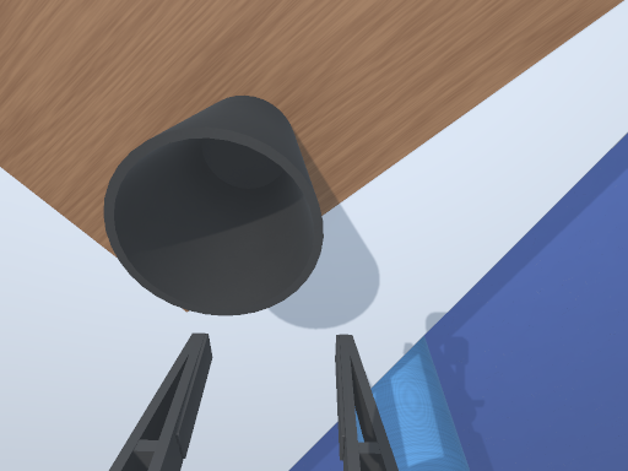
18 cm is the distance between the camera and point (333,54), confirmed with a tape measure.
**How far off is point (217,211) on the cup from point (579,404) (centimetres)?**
144.7 cm.

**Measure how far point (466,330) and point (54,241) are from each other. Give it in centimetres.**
104.6 cm.

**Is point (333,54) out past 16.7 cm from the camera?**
Yes.

